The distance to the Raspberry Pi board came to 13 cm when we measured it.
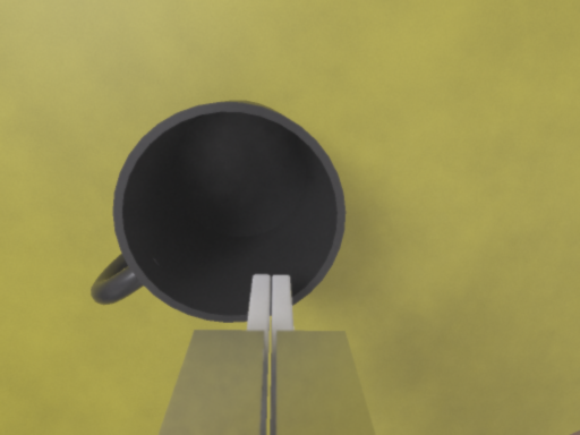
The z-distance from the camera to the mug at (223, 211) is 22.1 cm.
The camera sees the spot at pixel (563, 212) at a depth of 24.5 cm.
